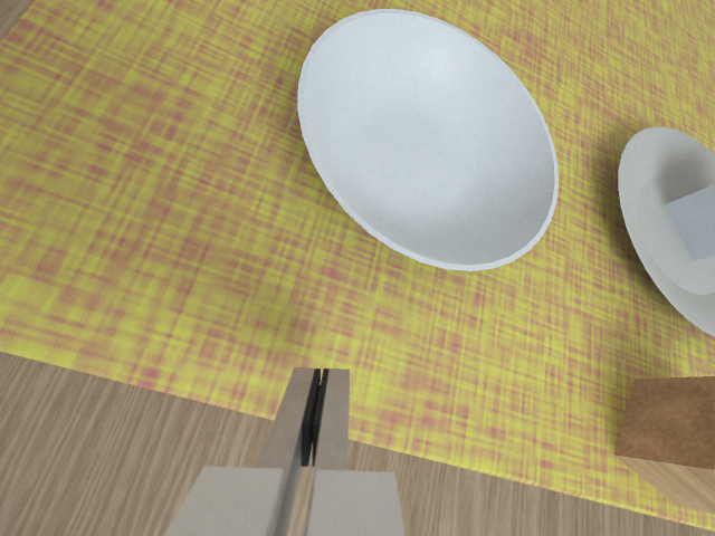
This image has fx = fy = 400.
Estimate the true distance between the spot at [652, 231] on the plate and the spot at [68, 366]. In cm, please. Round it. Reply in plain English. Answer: Approximately 38 cm.
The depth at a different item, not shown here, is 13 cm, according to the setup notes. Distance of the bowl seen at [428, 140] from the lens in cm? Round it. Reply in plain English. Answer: The depth is 25 cm.
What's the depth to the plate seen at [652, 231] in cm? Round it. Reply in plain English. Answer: Looks like 31 cm.
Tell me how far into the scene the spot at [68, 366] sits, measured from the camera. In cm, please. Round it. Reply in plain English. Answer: 16 cm, roughly.
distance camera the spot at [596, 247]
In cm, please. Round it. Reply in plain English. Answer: About 28 cm.
